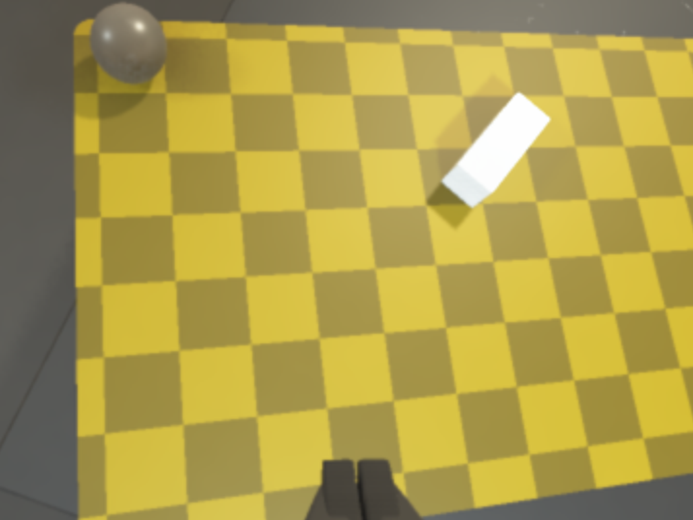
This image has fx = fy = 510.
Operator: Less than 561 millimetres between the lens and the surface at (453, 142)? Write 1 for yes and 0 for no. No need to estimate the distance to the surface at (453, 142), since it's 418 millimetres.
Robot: 1.
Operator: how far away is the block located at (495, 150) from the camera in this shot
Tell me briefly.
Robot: Depth: 389 millimetres.
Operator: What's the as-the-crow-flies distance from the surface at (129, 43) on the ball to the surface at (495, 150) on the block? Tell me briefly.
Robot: Straight line: 264 millimetres.
